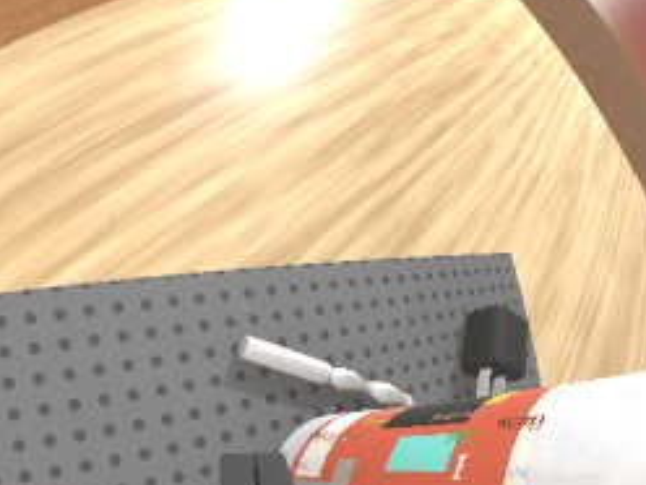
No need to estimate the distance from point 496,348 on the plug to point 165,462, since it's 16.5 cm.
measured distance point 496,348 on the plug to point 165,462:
16.5 cm
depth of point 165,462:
16.2 cm
